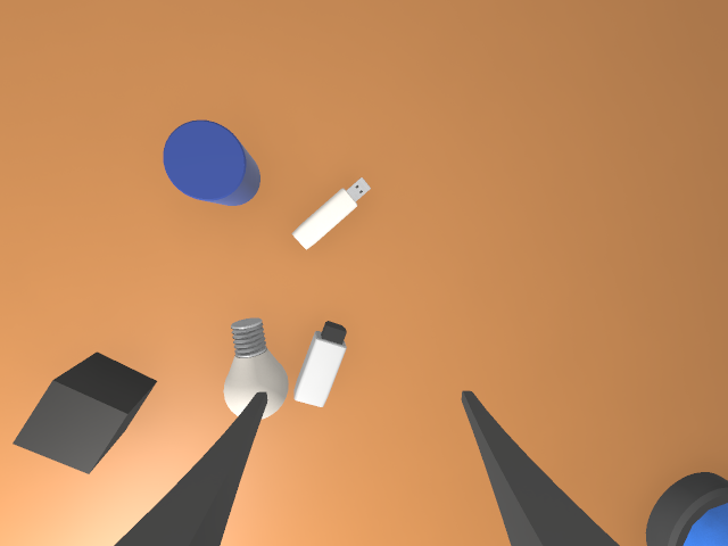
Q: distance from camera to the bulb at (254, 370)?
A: 7 inches.
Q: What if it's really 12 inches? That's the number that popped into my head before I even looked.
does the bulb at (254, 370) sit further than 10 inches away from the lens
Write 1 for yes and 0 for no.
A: 0
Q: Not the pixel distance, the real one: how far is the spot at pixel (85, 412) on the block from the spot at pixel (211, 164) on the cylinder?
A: 5 inches.
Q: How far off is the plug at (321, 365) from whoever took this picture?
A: 8 inches.
